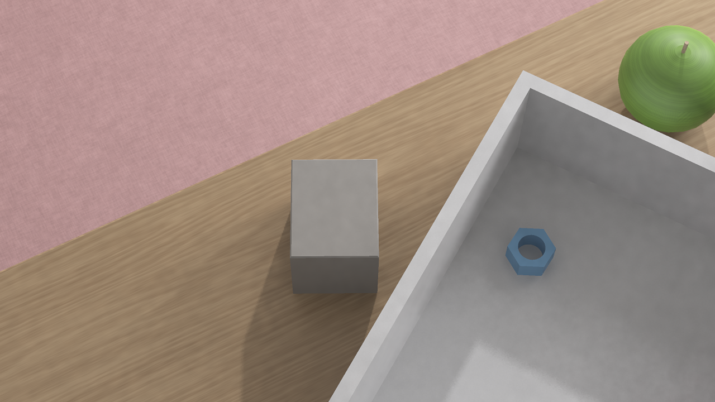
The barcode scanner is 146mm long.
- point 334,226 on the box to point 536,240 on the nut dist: 132mm.
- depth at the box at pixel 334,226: 813mm.
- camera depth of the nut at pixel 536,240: 857mm.
